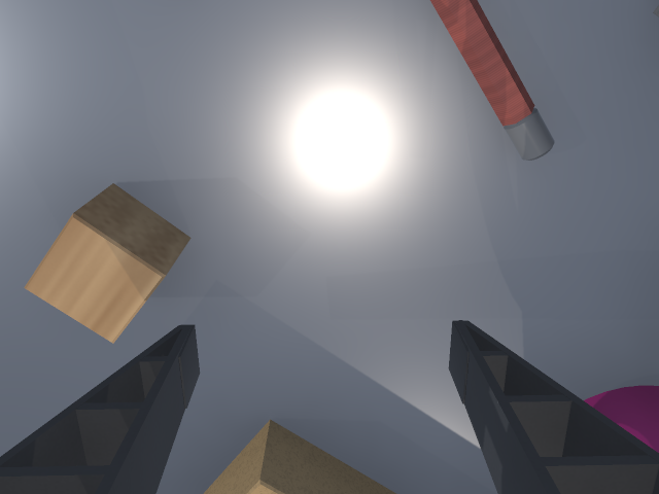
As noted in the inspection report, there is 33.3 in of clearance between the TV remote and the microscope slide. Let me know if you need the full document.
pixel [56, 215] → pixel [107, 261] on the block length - 1.7 in
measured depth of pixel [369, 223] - 7.2 in
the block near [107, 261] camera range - 6.2 in
